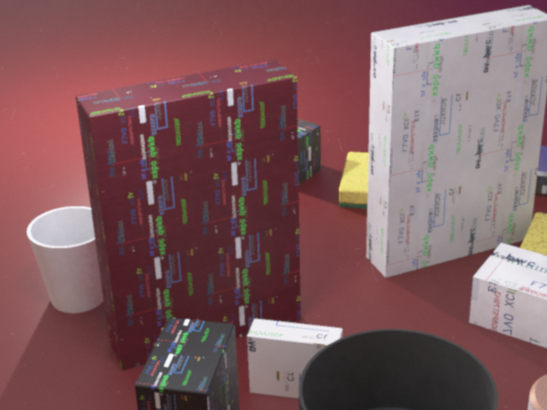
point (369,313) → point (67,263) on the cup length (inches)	13.1
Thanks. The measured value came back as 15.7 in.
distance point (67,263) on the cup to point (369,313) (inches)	15.7
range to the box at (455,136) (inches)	52.2
